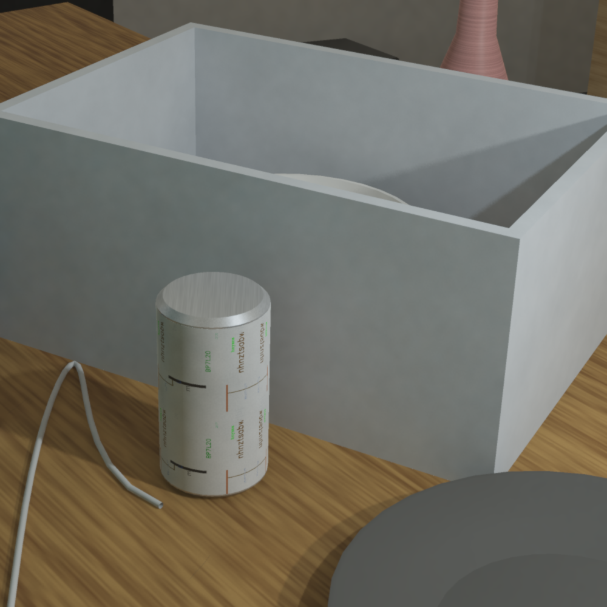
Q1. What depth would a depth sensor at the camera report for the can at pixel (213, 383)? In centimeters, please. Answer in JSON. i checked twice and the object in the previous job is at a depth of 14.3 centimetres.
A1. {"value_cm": 76}

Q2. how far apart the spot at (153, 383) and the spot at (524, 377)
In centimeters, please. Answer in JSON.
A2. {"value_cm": 25.6}

